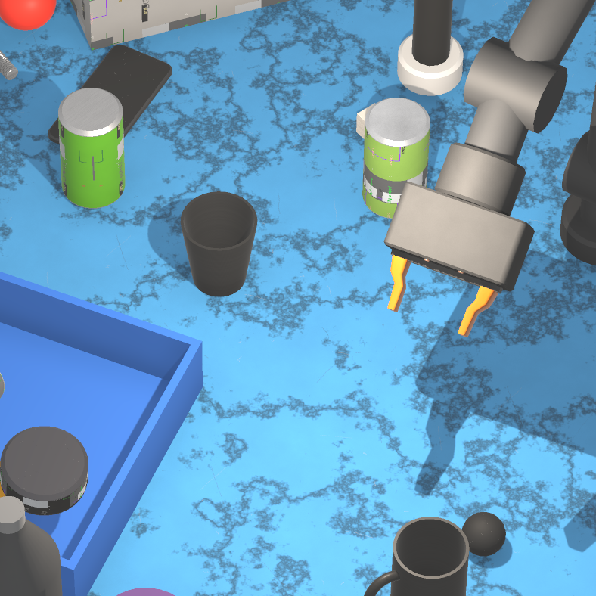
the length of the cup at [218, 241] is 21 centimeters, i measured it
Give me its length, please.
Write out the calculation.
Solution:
Actual size = 21.0 cm, as given
No estimate is needed, so the answer is 21.0 cm.
